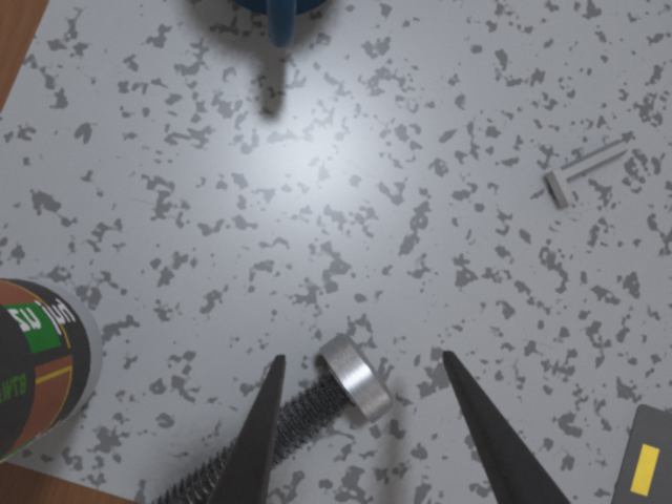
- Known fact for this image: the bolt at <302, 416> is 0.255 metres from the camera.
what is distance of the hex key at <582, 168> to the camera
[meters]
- About 0.306 metres
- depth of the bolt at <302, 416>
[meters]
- 0.255 metres
